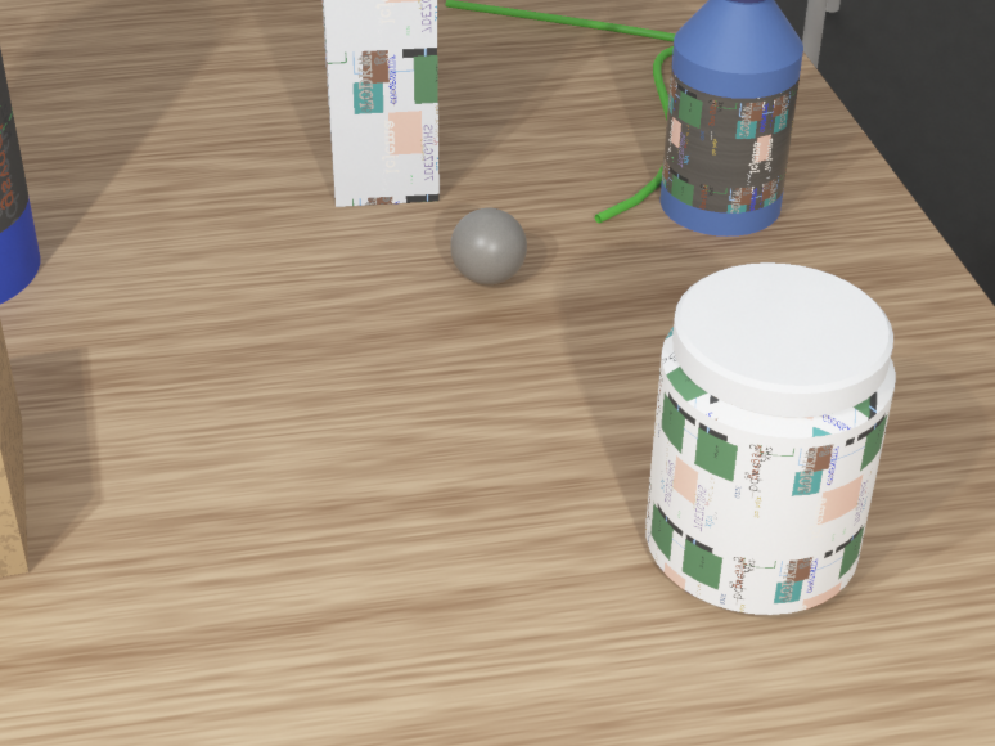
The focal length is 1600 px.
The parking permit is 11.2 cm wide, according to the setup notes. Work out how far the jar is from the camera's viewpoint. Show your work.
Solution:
Real size ≈ 8.6 cm
Opposite edges: (654, 427), (881, 449)
Size in pixels = √((881 − 654)² + (449 − 427)²) = 228 px
Distance = focal length × real size / size in pixels = 1600 × 8.6 / 228 = 60.4 cm
